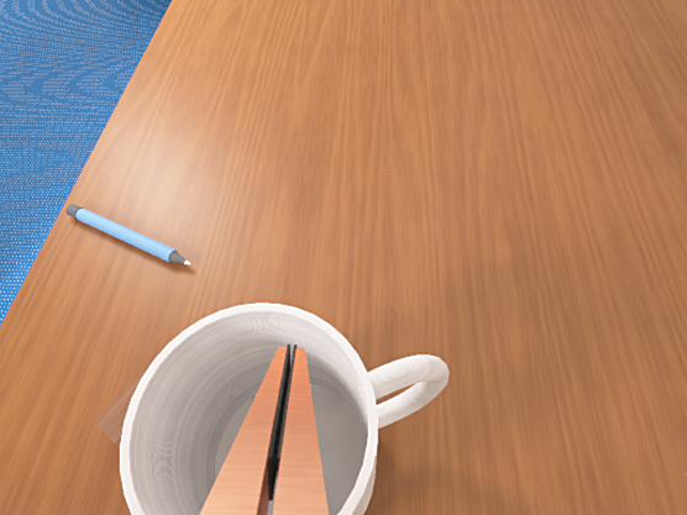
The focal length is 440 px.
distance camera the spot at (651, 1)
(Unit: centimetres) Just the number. 42.2
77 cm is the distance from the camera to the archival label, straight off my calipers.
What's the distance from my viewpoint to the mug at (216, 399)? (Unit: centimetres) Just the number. 20.9
